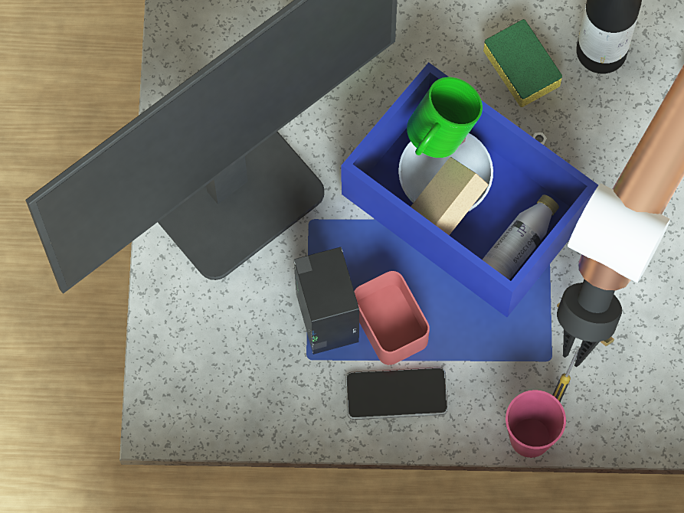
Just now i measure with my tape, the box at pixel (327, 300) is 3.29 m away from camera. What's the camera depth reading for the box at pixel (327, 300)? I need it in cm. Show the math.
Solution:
Depth = 329.0 cm (as stated)
So the depth is 329.0 cm.
